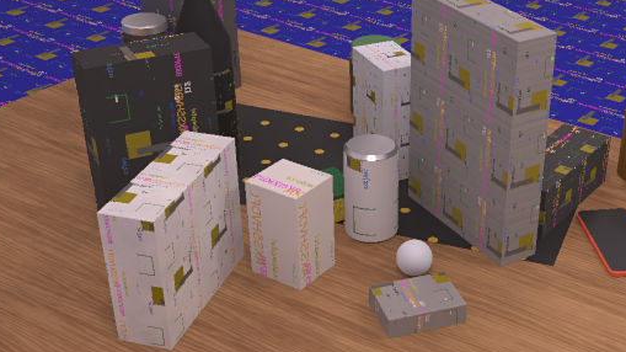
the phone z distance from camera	125 centimeters
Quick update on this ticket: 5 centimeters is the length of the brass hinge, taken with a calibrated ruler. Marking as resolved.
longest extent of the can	13 centimeters
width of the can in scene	6 centimeters
